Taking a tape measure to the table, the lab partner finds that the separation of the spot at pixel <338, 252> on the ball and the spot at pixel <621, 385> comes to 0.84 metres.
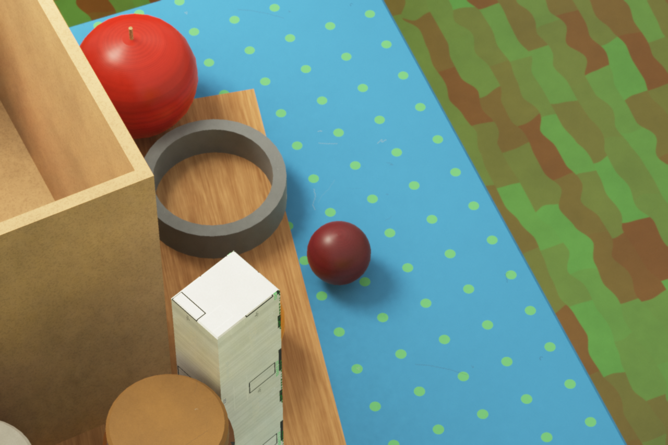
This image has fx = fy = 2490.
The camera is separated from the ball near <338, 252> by 1.56 metres.
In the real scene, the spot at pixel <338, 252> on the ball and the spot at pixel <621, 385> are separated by 0.84 metres, point to point.
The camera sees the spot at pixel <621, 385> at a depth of 2.35 metres.
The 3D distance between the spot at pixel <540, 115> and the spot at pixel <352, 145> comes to 0.9 metres.
